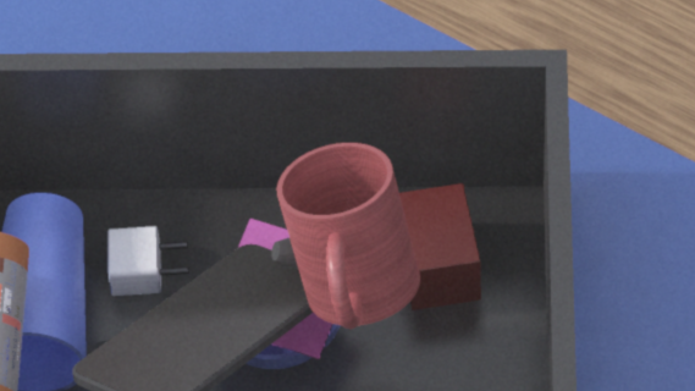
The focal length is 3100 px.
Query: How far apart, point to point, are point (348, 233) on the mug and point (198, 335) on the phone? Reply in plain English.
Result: 11 cm or so.
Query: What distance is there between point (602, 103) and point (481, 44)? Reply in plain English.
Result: Somewhere around 13 cm.
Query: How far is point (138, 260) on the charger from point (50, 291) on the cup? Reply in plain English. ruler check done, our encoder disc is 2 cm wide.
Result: That's roughly 7 cm.
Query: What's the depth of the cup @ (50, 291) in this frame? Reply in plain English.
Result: Maybe 181 cm.
